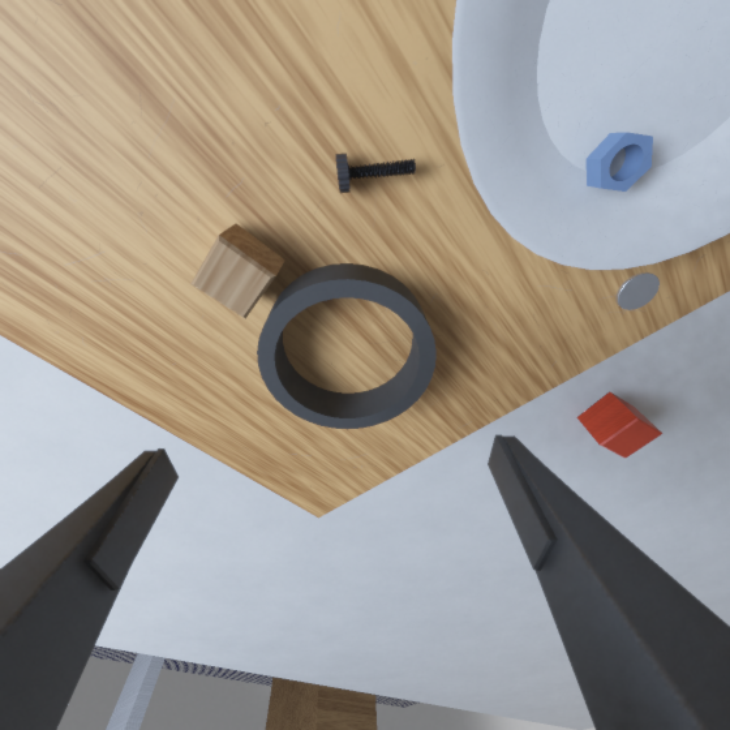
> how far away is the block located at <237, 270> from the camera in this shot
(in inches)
Measured from the camera, the block located at <237, 270> is 5.5 inches away.
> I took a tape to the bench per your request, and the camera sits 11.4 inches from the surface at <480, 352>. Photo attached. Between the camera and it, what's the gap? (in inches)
Measured from the camera, the surface at <480, 352> is 11.4 inches away.
